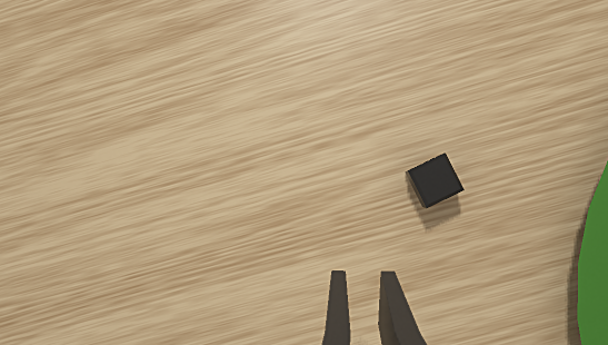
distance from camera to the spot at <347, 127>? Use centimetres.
20.3 cm
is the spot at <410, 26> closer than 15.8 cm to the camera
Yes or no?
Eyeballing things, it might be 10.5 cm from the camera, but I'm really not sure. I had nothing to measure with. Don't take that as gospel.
no
